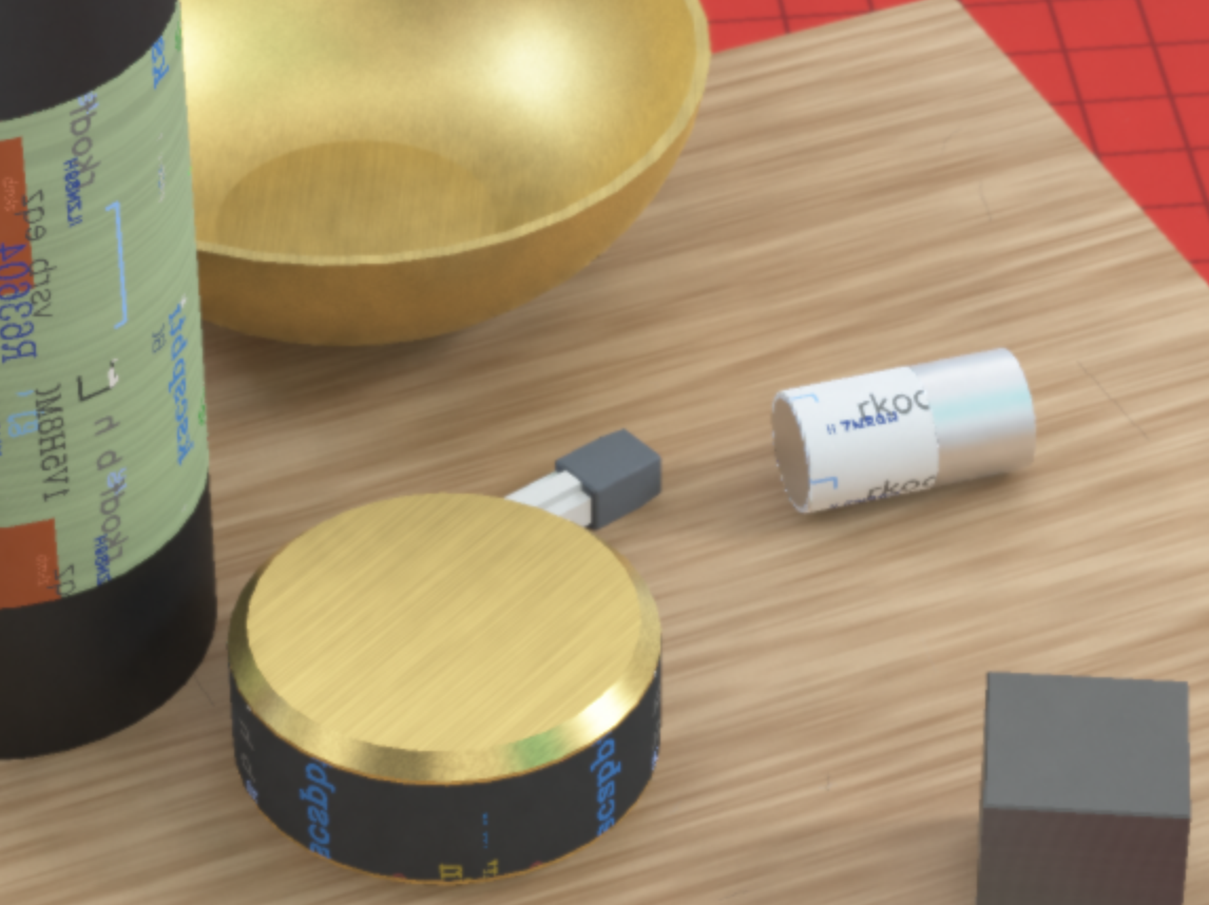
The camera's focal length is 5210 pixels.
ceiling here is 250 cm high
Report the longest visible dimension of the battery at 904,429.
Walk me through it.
Depth ≈ 109.0 cm
Opposite edges: (775, 455), (1030, 404)
Size in pixels = √((1030 − 775)² + (455 − 404)²) = 260 px
Actual size = depth × size in pixels / focal length = 109.0 × 260 / 5210 = 5.4 cm
